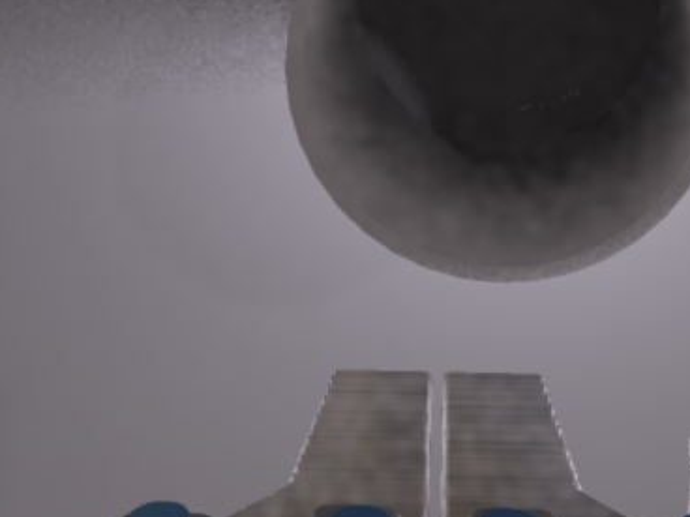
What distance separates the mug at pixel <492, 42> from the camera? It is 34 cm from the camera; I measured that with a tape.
34 cm
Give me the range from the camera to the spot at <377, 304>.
37 cm
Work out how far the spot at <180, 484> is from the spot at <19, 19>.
15 cm
